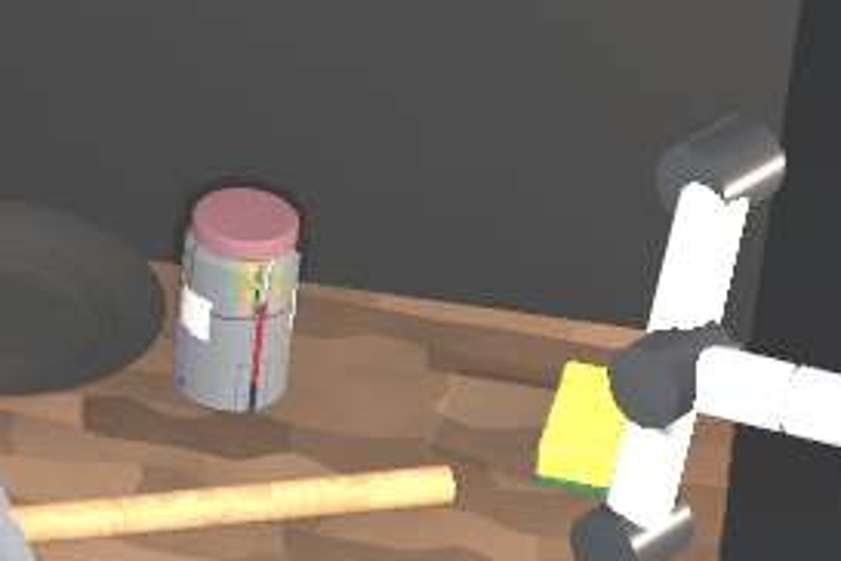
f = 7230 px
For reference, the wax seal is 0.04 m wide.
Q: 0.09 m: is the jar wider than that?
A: no
